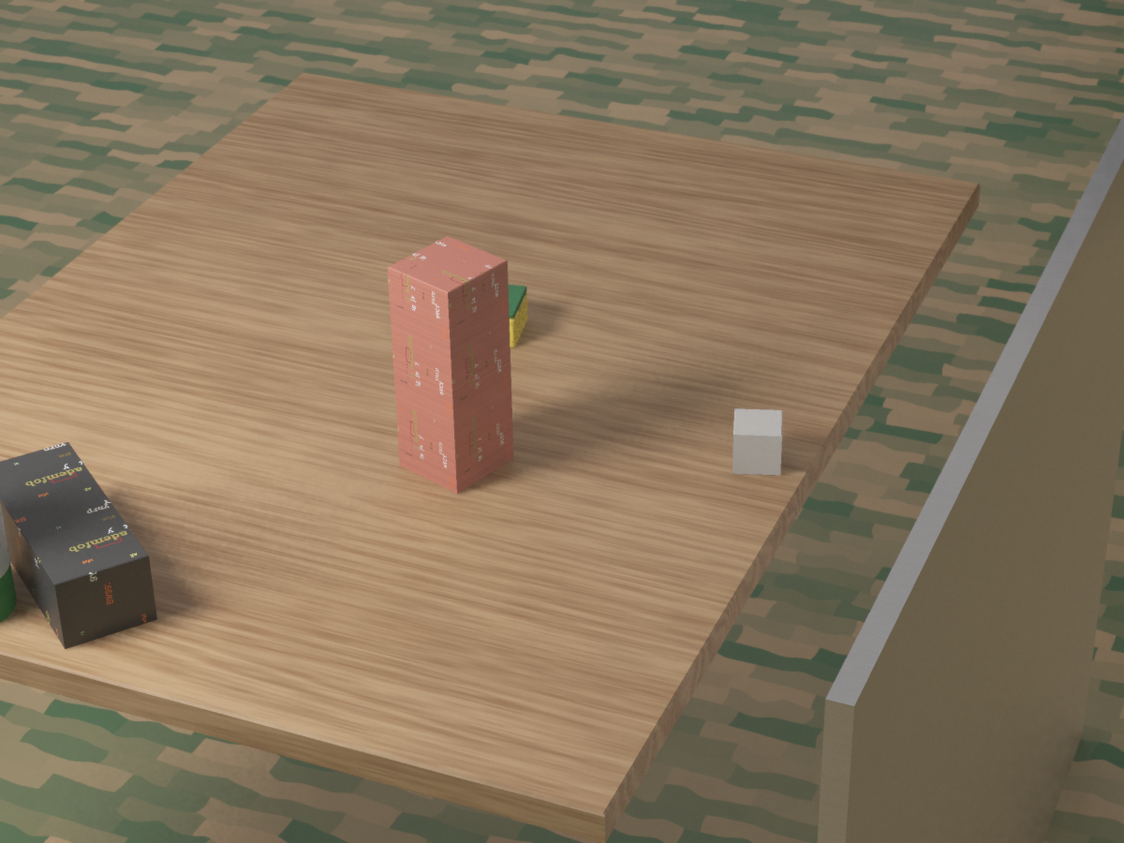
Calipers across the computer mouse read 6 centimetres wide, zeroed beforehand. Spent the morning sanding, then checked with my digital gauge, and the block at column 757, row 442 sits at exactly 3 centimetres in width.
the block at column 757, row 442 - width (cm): 3
